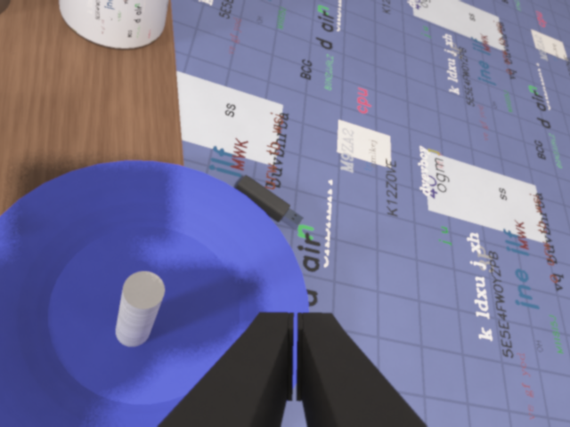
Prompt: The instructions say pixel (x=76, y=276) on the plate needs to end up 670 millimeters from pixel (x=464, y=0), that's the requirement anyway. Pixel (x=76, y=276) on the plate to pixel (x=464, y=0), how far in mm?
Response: 527

